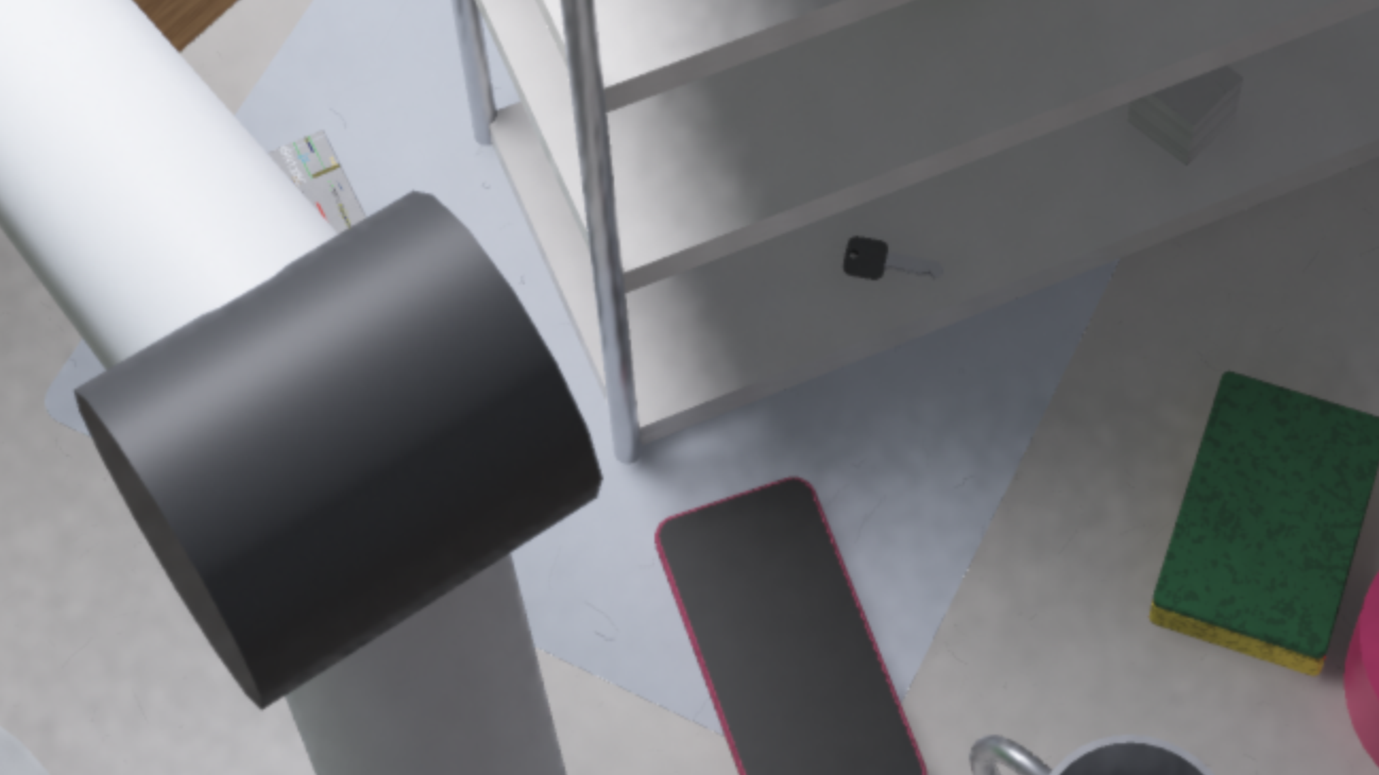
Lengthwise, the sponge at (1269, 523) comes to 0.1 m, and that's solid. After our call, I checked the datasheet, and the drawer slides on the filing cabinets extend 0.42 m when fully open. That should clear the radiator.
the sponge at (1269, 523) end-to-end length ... 0.1 m
